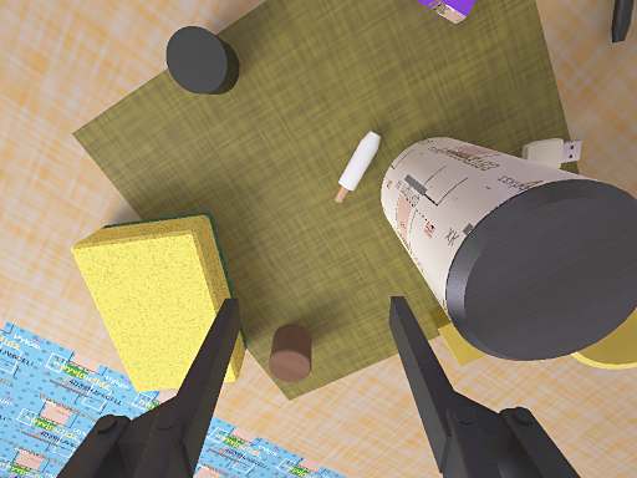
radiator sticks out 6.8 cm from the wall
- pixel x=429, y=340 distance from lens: 26.5 cm
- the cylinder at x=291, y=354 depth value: 23 cm
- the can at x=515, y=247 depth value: 9.9 cm
